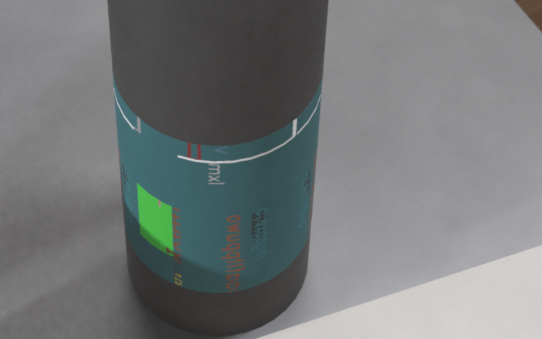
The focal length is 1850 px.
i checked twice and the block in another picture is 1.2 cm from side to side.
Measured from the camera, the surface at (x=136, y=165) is 79 cm away.
